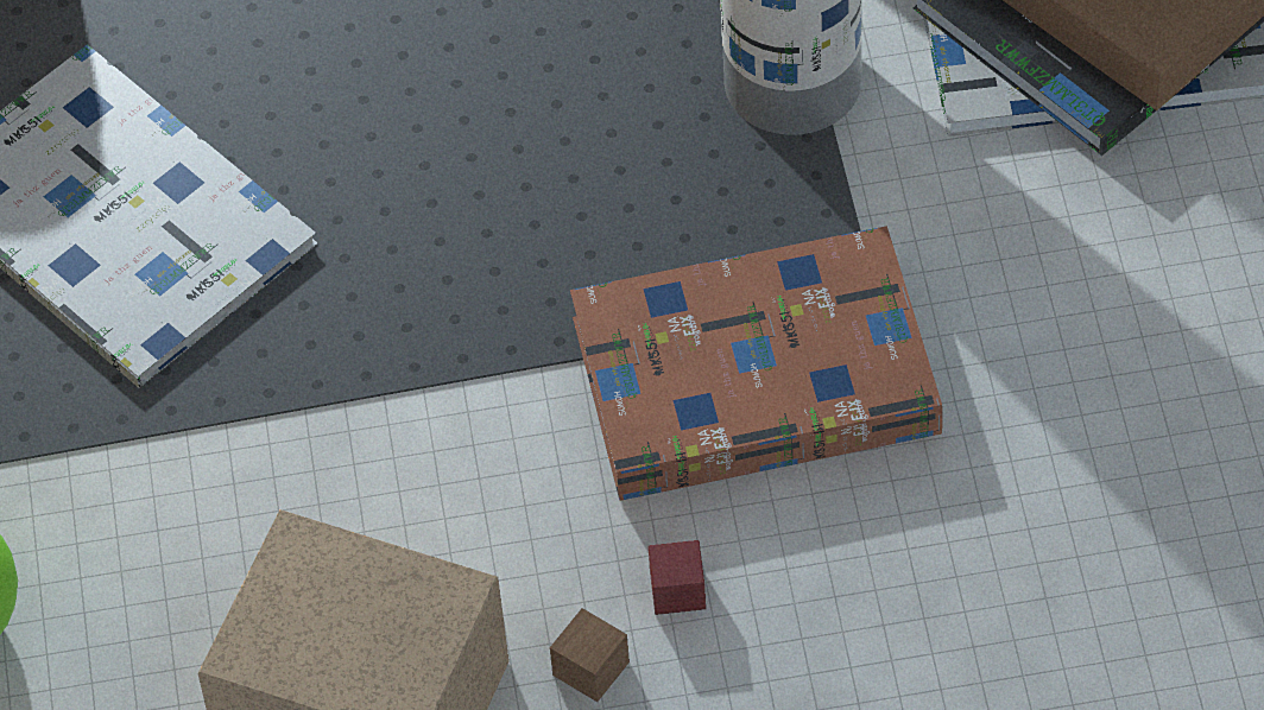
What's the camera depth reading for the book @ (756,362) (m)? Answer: 2.4 meters
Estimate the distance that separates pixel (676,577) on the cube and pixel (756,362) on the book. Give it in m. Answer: 0.13 meters
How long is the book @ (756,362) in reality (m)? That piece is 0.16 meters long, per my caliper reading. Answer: 0.16 meters
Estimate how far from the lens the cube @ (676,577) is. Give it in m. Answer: 2.15 meters
